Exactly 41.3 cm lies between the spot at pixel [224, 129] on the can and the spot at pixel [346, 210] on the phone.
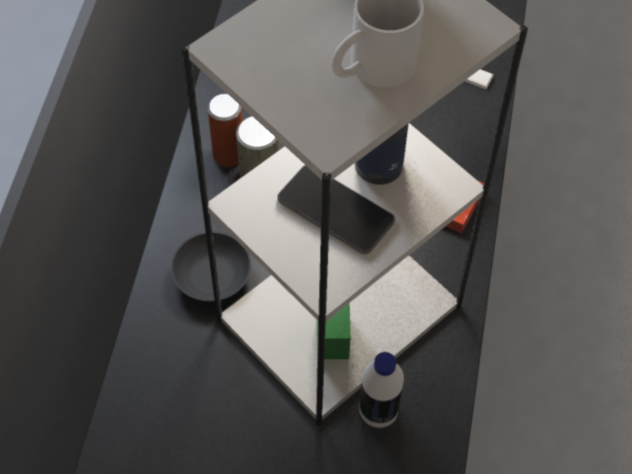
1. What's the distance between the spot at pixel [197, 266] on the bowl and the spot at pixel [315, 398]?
I get 29.2 cm.
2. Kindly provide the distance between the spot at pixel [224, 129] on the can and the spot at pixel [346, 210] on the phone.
It comes to 41.3 cm.
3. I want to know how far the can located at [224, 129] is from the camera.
The depth is 185.2 cm.
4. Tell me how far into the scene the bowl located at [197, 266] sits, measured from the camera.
It's 184 cm away.
